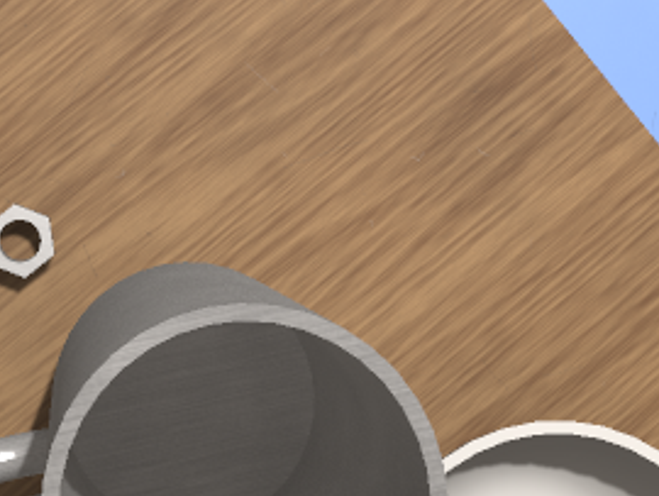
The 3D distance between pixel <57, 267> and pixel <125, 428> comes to 4.4 centimeters.
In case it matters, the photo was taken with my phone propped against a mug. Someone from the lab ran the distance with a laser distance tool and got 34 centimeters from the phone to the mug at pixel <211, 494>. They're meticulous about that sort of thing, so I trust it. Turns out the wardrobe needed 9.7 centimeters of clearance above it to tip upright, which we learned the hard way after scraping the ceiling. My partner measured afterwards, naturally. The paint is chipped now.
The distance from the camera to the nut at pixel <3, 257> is 32.2 centimeters.
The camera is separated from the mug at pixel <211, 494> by 34 centimeters.
